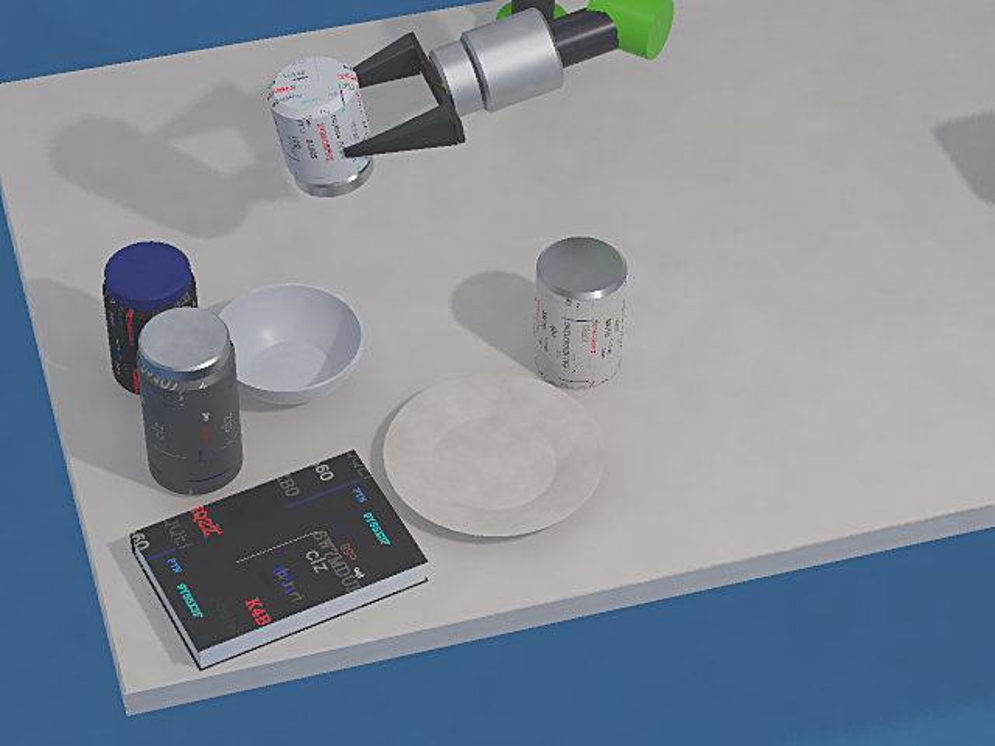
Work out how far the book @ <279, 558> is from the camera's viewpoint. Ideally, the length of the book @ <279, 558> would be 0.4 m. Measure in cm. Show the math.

Physical size ≈ 19.5 cm
Opposite edges: (162, 603), (394, 511)
Size in the image = √((394 - 162)² + (603 - 511)²) = 250 px
Focal length ≈ 2710 px
Depth = focal length · physical size / size in the image = 2710 · 19.5 / 250 = 211.4 cm
